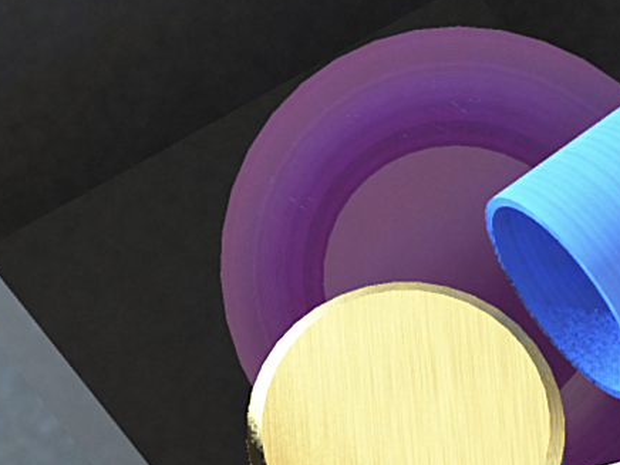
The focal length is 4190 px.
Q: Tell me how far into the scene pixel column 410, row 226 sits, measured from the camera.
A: ~126 centimeters
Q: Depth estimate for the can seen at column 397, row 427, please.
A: ~112 centimeters
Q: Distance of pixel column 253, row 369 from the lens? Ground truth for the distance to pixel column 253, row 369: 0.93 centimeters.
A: Roughly 123 centimeters. The 0.93 centimeters figure must have the wrong number or unit.
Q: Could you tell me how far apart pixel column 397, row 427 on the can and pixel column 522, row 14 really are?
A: ~32 centimeters
